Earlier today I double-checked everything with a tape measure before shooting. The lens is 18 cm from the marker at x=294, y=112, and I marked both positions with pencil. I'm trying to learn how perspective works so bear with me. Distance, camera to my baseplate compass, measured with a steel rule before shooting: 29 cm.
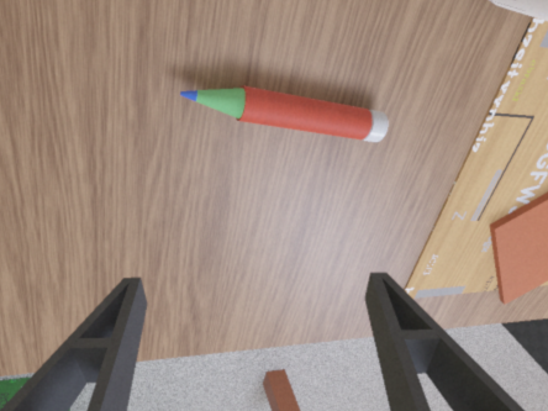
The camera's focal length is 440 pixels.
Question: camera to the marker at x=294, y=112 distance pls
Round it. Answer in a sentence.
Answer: Measured from the camera, the marker at x=294, y=112 is 18 cm away.

